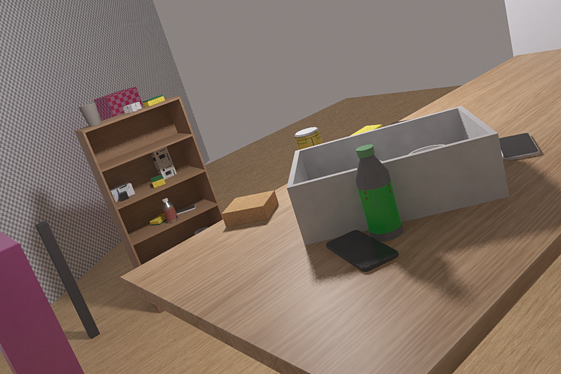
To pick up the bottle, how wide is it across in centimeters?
5.7 cm

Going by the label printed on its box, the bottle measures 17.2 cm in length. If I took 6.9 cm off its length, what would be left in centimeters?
10.3 cm

